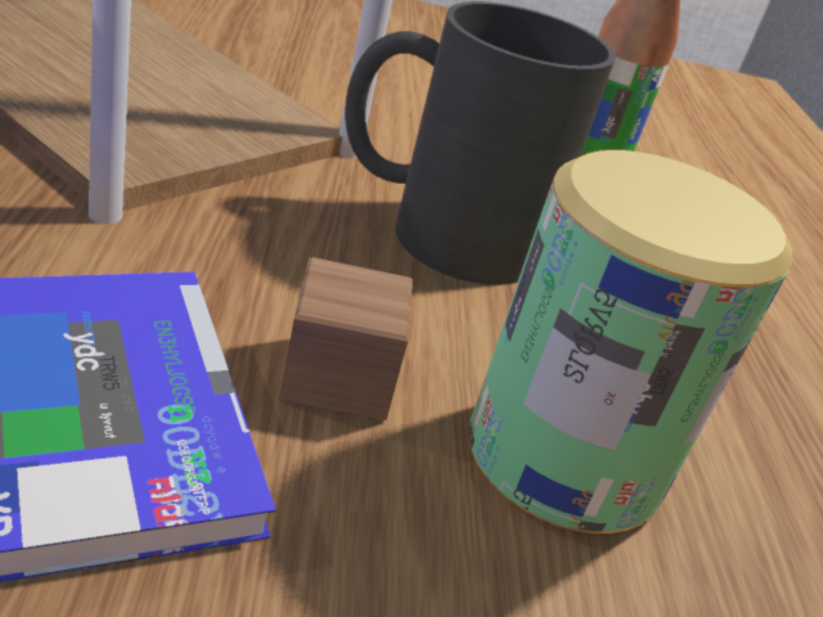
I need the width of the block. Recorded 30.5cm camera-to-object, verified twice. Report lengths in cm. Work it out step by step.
Depth ≈ 30.5 cm (as stated)
Endpoints: (293, 328), (405, 350)
Span in pixels = √((405 - 293)² + (350 - 328)²) = 114 px
Focal length ≈ 900 px
Actual span = depth · span in pixels / focal length = 30.5 · 114 / 900 = 3.9 cm
